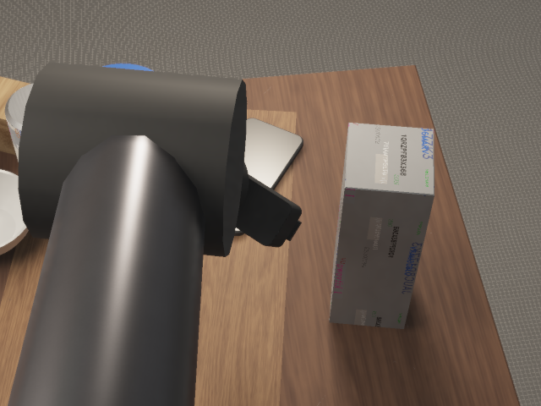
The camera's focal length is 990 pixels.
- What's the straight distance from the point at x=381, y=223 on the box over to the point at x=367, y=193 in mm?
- 40 mm
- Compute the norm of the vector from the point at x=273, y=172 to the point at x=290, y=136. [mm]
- 53 mm
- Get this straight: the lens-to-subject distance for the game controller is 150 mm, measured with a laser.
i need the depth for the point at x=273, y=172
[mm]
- 1037 mm
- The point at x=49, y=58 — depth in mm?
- 2491 mm
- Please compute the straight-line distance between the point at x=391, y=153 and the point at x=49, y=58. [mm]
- 1841 mm
